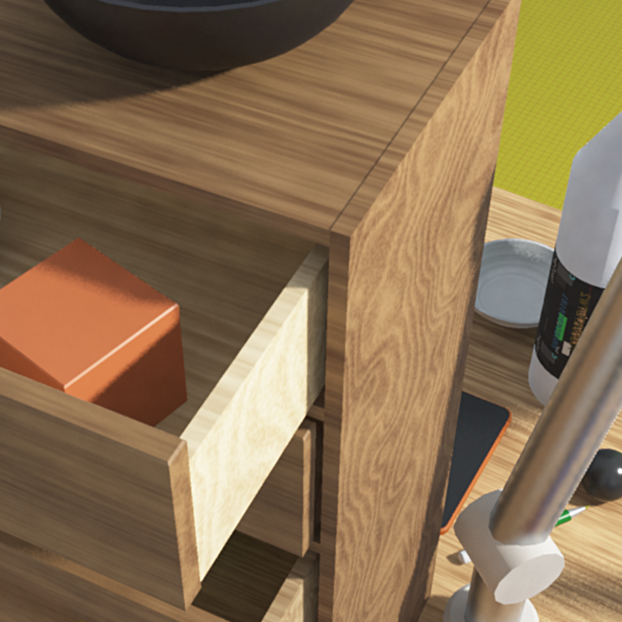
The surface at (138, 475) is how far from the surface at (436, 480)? 16.8 inches
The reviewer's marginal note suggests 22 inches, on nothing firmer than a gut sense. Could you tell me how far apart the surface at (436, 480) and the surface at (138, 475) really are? 16.8 inches
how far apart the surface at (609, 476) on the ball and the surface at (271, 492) 19.2 inches
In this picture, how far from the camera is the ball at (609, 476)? 39.4 inches
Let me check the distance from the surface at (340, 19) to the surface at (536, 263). 26.3 inches
